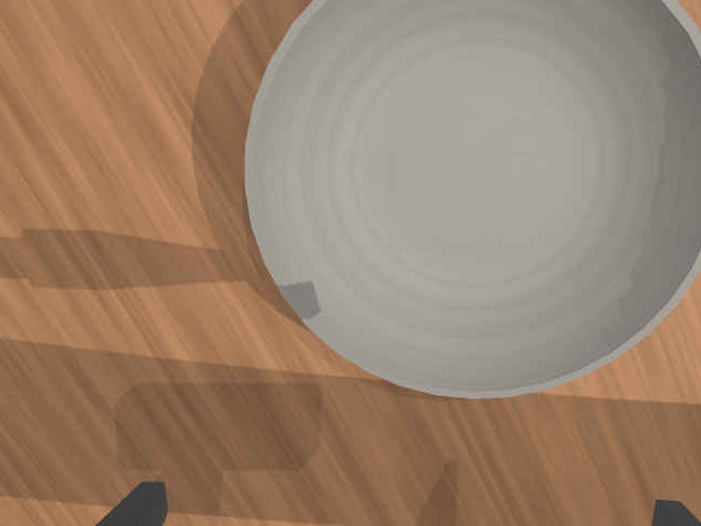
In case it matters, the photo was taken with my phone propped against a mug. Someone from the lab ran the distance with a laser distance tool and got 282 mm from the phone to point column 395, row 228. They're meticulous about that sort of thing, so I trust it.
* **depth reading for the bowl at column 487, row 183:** 271 mm
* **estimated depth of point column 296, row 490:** 341 mm
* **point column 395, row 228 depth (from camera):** 282 mm
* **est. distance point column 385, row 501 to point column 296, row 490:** 47 mm
